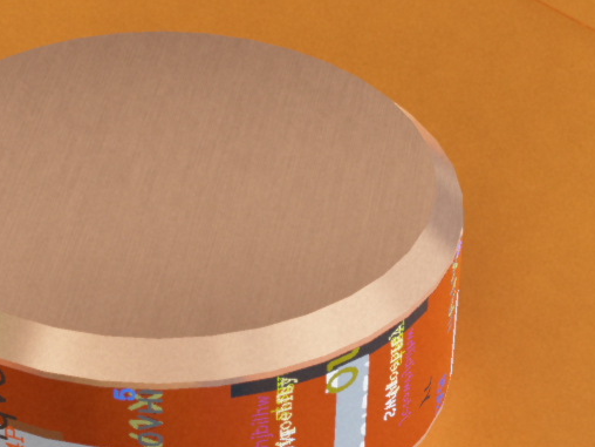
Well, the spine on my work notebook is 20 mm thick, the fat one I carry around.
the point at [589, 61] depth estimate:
438 mm
